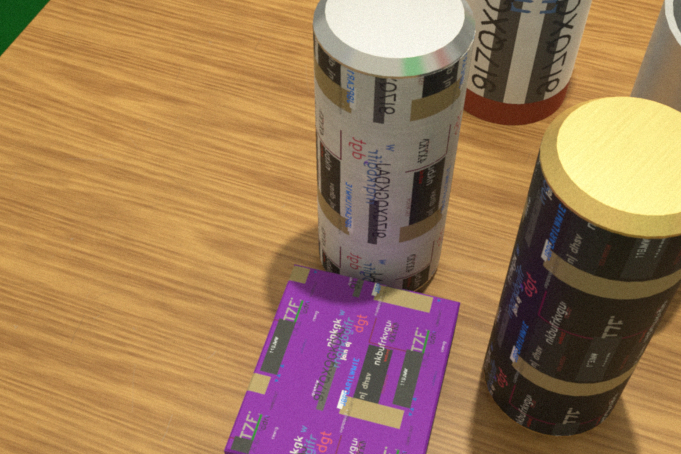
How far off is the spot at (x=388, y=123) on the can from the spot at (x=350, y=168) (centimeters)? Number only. 3
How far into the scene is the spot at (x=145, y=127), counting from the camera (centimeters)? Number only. 44.3
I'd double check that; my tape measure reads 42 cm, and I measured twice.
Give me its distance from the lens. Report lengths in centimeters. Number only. 42
